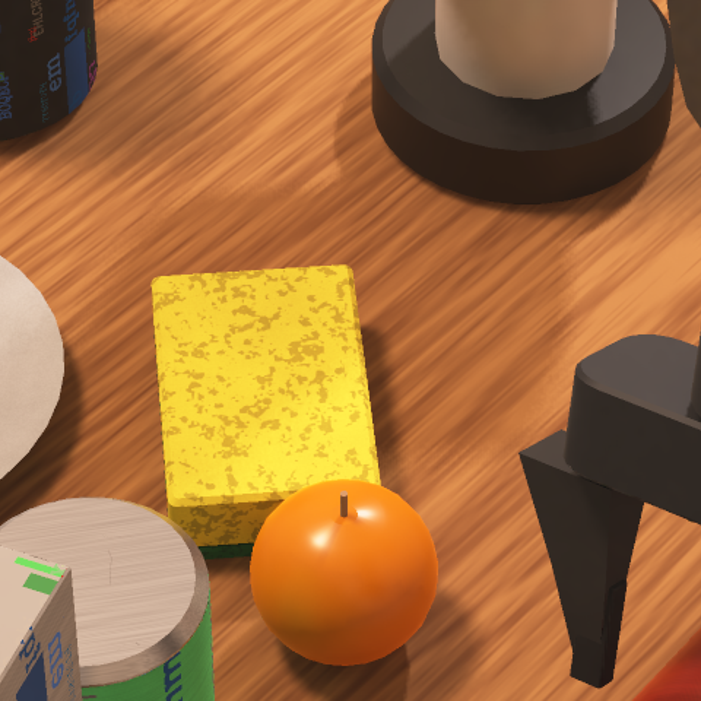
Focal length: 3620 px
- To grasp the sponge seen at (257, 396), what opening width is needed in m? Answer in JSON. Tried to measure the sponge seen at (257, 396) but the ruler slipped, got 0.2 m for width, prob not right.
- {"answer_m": 0.07}
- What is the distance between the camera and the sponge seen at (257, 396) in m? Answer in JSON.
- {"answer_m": 1.24}
